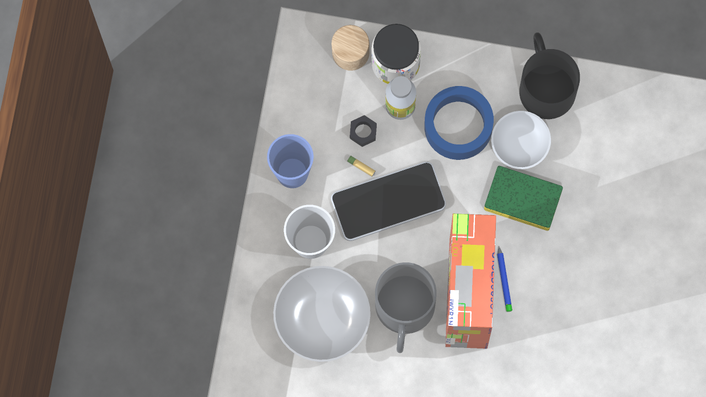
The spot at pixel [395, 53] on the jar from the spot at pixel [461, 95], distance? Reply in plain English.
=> approx 0.4 feet
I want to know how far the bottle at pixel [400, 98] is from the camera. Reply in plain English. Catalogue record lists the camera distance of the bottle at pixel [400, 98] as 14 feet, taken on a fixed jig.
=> 14 feet, going by the figure you gave.
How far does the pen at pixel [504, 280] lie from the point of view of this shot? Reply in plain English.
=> Depth: 14.1 feet.
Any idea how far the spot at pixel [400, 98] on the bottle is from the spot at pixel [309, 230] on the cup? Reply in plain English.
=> I get 0.8 feet.
